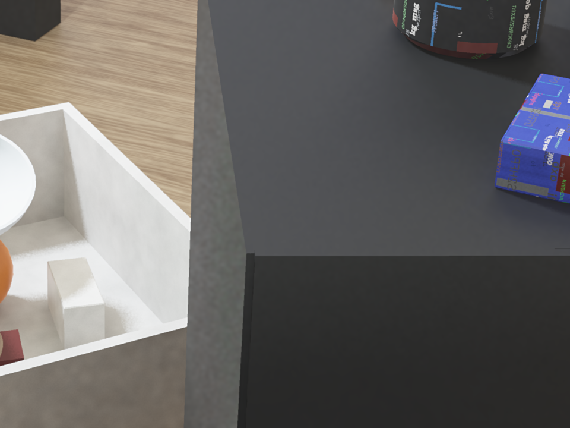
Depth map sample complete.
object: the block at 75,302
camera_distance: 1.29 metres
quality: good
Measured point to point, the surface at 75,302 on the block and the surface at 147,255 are 0.086 metres apart.
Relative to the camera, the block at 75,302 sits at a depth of 1.29 metres.
